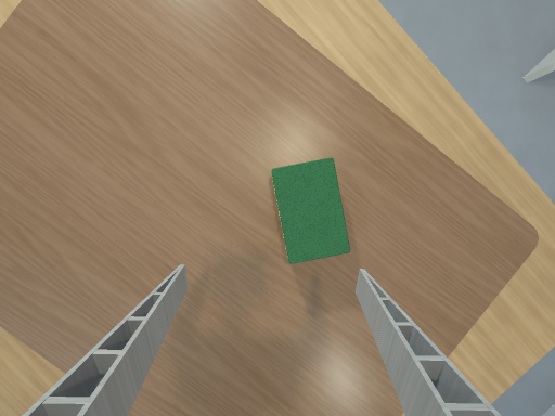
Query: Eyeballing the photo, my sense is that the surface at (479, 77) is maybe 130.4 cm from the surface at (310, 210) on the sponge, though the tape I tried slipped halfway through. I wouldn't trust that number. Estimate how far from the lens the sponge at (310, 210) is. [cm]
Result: 20.7 cm
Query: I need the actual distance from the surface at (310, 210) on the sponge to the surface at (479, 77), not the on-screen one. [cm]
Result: 141.2 cm
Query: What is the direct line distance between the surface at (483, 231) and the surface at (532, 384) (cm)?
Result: 160.9 cm
